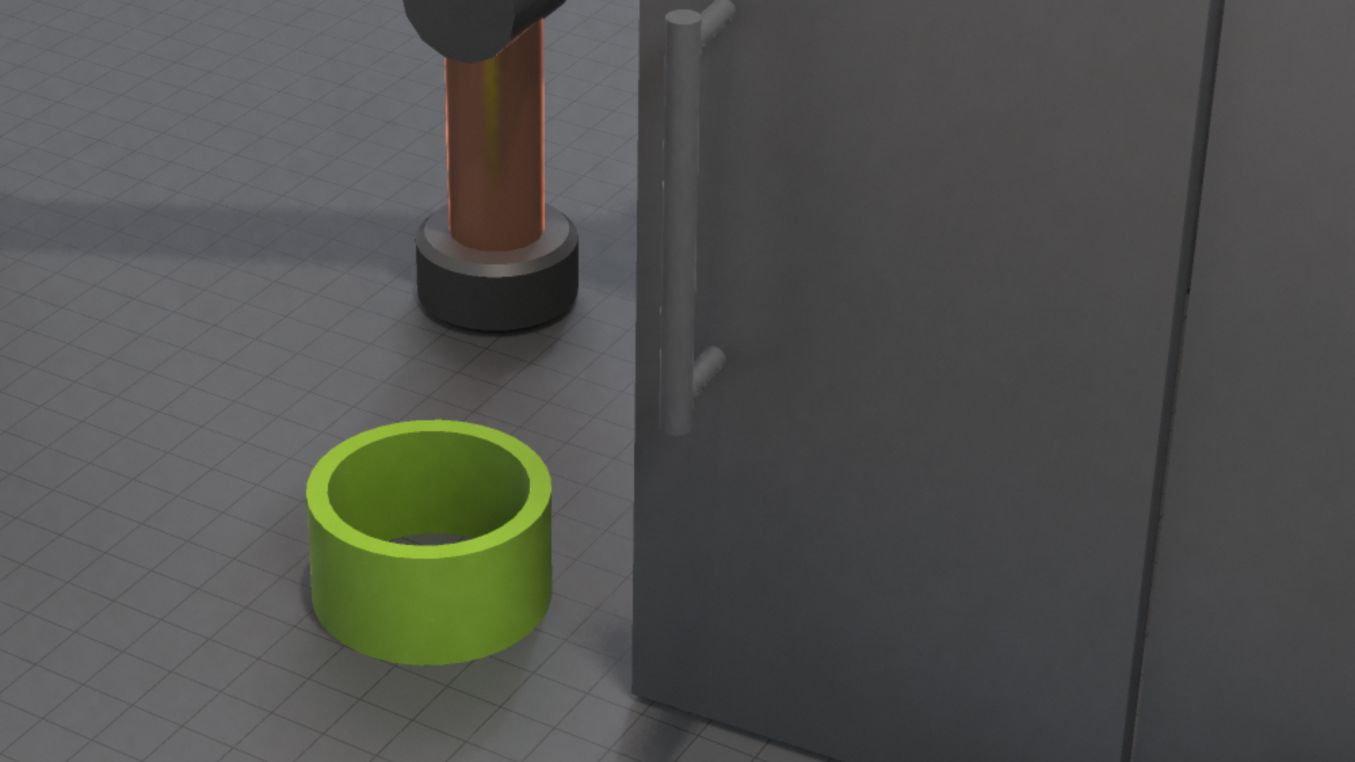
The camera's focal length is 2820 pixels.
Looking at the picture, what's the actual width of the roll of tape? around 8.9 cm
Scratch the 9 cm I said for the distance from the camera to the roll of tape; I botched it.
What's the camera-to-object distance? around 101.9 cm
